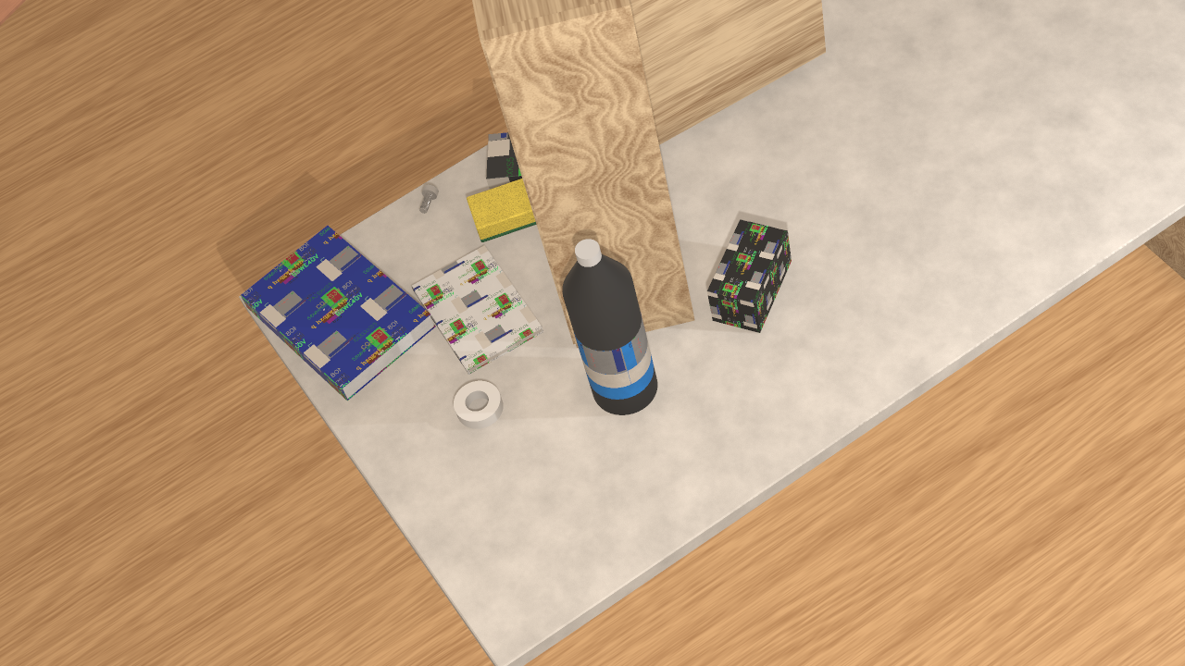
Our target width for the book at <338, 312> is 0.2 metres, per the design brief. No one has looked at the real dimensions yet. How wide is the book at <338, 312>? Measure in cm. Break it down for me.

Distance: about 256.3 cm
Edge pixels: (297, 354), (377, 268)
Size in the image = sqrt((377 - 297)^2 + (354 - 268)^2) = 117 px
Focal length: about 1850 px
Real size = distance * size in the image / focal length = 256.3 * 117 / 1850 = 16.2 cm
